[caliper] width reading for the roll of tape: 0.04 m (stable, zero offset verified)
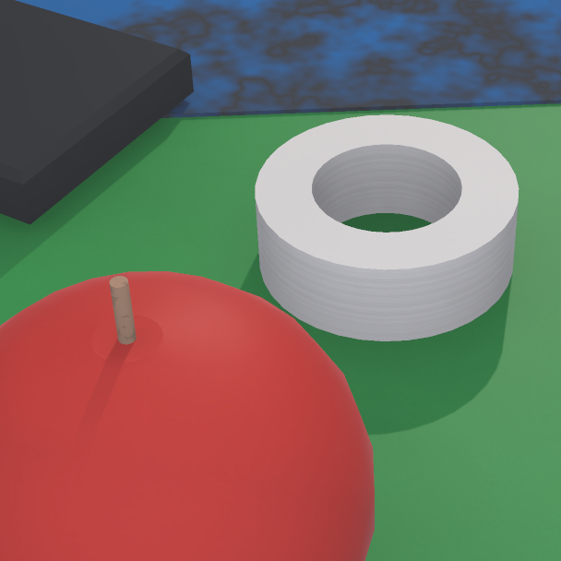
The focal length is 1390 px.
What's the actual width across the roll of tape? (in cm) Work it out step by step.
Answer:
Real size ≈ 4.0 cm (from the question)
There's nothing to calculate: the width is 4.0 cm.
